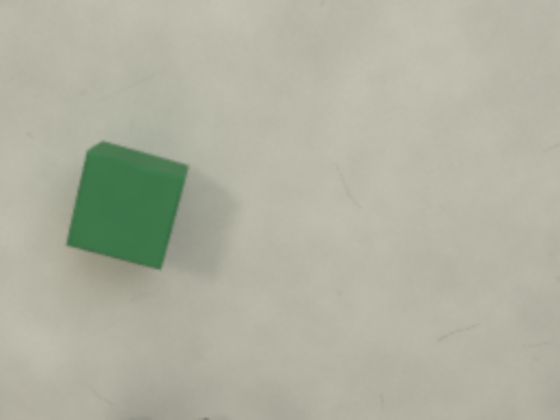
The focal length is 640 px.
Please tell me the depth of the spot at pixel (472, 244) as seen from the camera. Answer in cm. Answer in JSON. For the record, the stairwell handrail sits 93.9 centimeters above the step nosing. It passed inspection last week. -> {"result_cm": 22.3}
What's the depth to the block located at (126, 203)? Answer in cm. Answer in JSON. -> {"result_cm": 17.9}
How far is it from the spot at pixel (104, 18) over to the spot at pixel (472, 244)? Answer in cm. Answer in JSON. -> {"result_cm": 14}
